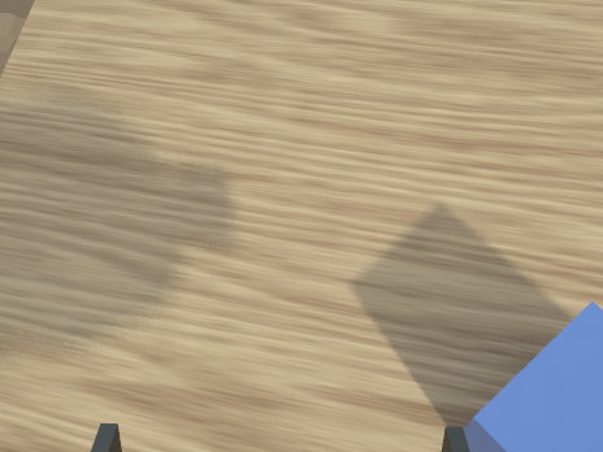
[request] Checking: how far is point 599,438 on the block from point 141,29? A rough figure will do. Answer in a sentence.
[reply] Going straight from point 599,438 on the block to point 141,29 covers 31 cm.
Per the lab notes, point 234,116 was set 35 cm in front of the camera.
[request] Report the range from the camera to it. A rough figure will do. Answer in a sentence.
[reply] Point 234,116 sits 35 cm from the camera.
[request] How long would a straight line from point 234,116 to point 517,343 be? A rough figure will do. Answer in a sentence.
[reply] Taking depth into account, point 234,116 and point 517,343 are 18 cm apart.
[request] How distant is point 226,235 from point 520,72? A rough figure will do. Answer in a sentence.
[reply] Measured point to point, point 520,72 and point 226,235 are 17 cm apart.
